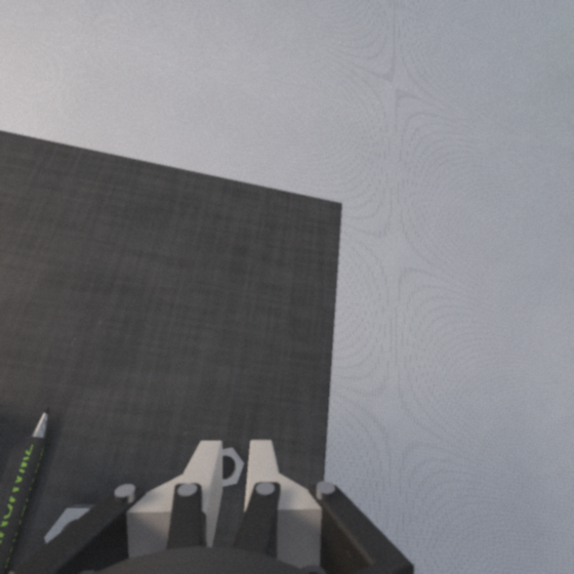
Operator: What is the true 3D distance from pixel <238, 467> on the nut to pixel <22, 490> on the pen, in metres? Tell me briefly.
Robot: About 0.114 metres, straight-line.
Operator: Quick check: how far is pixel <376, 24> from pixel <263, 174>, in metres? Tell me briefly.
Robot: Close to 1.054 metres.
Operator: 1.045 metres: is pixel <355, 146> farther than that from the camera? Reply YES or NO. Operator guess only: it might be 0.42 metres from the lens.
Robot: YES.
